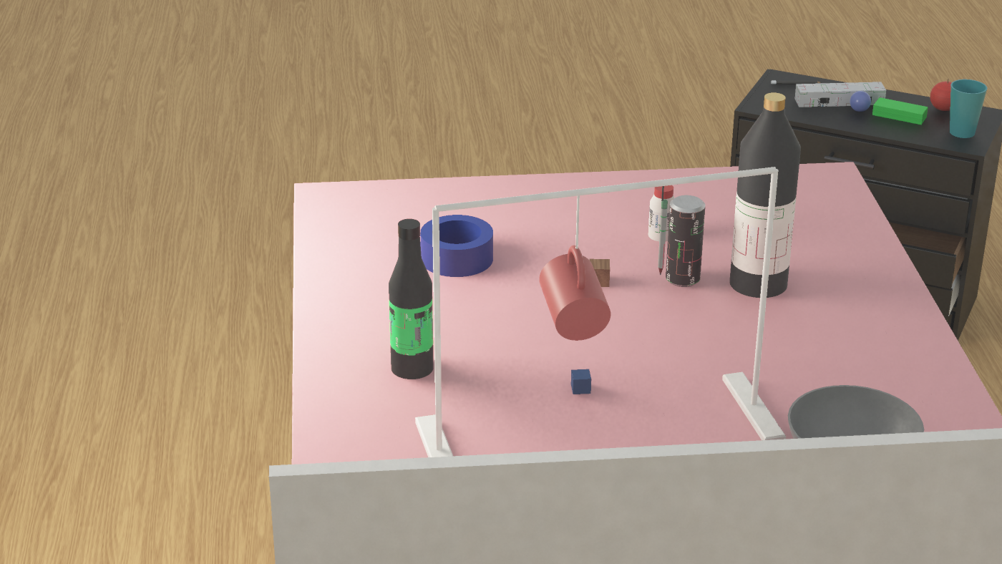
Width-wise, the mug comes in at 0.07 m.
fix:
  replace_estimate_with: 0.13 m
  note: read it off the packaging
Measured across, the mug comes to 0.13 m.
